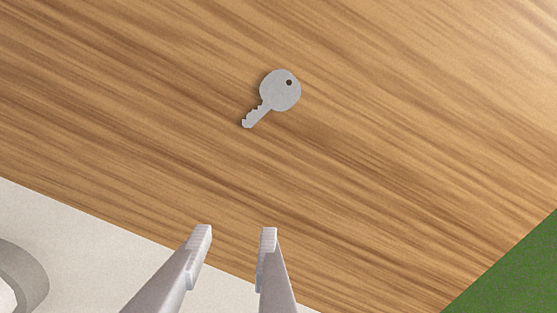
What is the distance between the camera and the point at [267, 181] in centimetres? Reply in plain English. The distance from the camera to the point at [267, 181] is 21cm.
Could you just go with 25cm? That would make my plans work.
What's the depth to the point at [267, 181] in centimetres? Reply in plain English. In camera coordinates, the point at [267, 181] has a depth of 21cm.
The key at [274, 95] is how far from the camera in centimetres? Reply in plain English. The key at [274, 95] is at a depth of 18cm.
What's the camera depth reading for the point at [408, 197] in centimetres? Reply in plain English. The camera sees the point at [408, 197] at a depth of 21cm.
